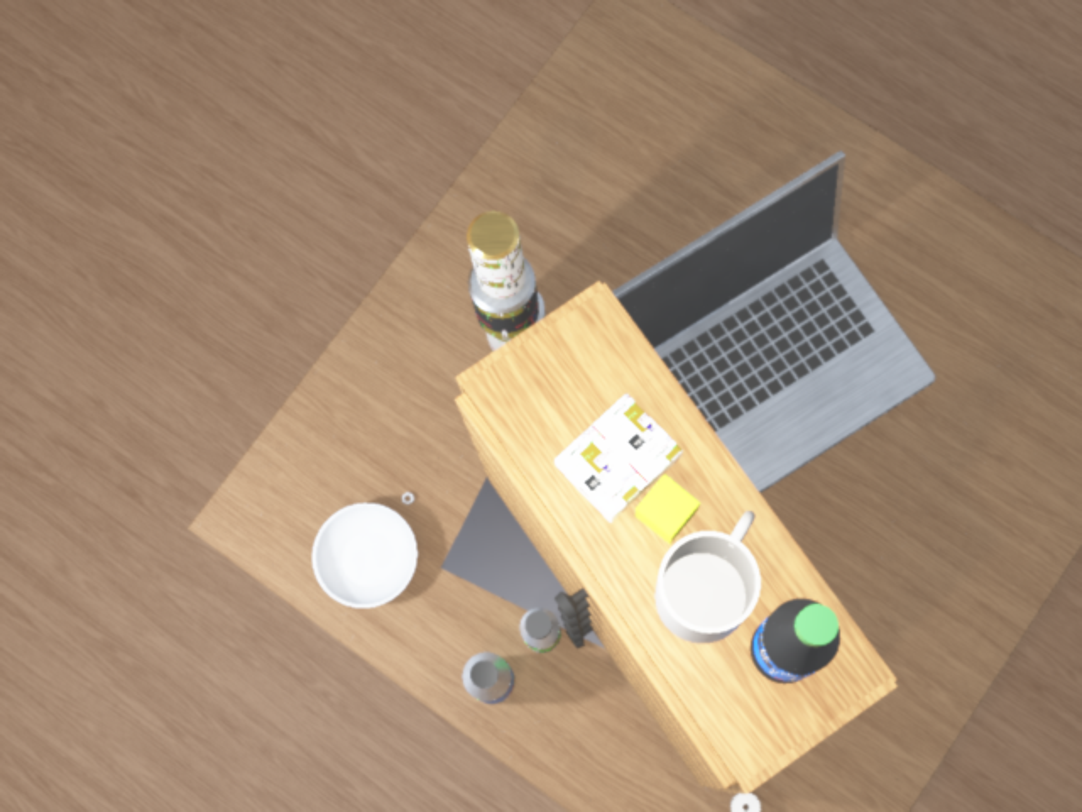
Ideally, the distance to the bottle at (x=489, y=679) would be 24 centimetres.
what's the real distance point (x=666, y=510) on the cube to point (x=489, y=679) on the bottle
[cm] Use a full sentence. From point (x=666, y=510) on the cube to point (x=489, y=679) on the bottle it is 41 centimetres.
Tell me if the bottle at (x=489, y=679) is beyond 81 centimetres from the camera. Yes
